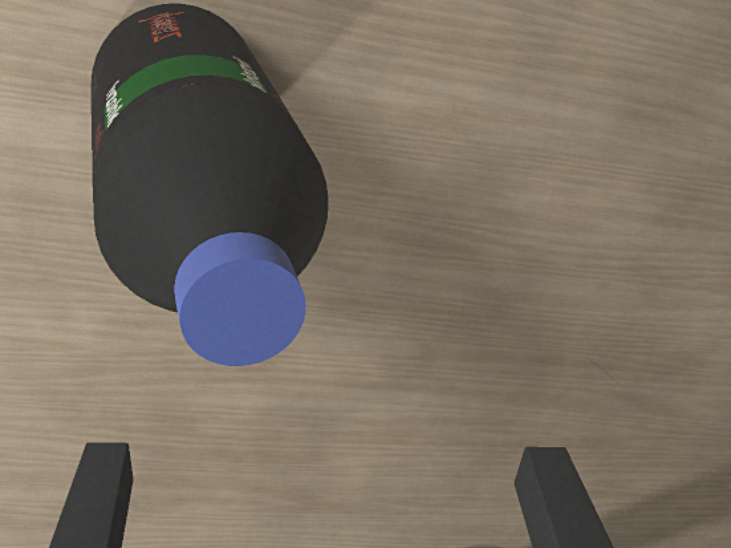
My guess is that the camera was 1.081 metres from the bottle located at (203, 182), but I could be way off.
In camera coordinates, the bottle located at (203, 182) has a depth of 0.202 metres.
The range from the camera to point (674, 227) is 0.442 metres.
